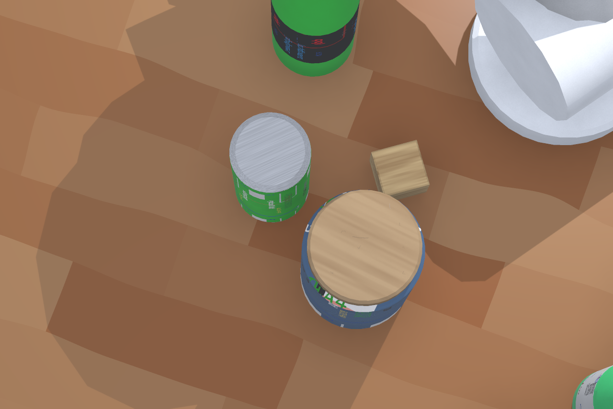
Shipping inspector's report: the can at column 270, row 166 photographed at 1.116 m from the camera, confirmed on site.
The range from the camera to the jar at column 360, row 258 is 1.096 m.
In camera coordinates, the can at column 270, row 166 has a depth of 1.116 m.
